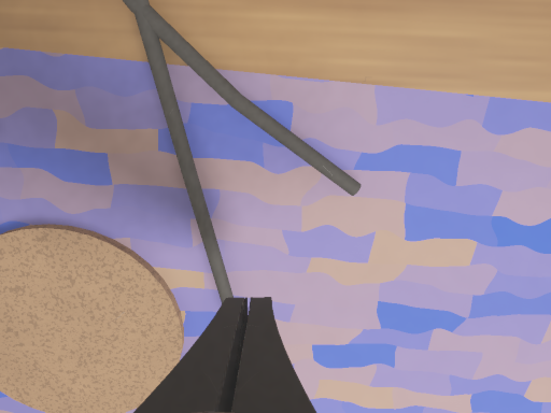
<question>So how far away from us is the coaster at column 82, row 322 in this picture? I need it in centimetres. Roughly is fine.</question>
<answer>Approximately 16 centimeters.</answer>
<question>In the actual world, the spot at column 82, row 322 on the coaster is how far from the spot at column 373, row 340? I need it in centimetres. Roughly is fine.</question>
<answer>Approximately 13 centimeters.</answer>
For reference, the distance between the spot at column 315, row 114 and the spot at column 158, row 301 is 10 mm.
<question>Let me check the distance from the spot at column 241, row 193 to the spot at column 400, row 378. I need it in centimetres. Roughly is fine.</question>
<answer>Approximately 12 centimeters.</answer>
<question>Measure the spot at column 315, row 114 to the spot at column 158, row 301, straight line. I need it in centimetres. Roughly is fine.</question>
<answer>About 10 centimeters, going by the photo. Is 10 mm a typo?</answer>
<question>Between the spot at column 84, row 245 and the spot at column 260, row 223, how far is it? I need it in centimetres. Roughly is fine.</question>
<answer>Approximately 7 centimeters.</answer>
